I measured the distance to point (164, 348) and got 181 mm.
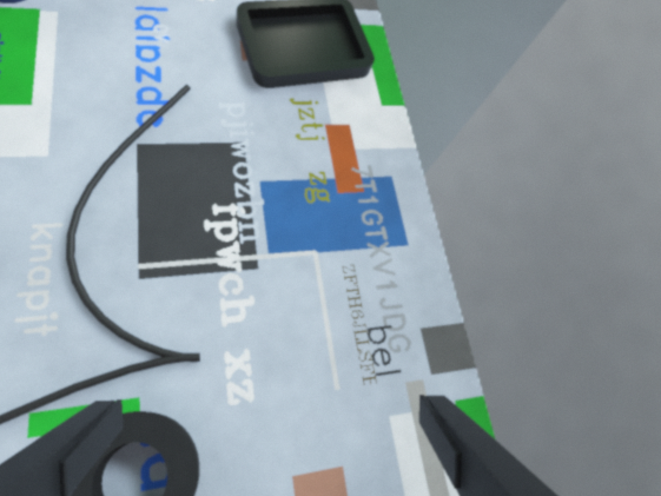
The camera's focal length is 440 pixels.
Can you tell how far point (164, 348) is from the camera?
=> 181 mm
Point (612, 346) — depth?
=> 425 mm
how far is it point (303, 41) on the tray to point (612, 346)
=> 391 mm
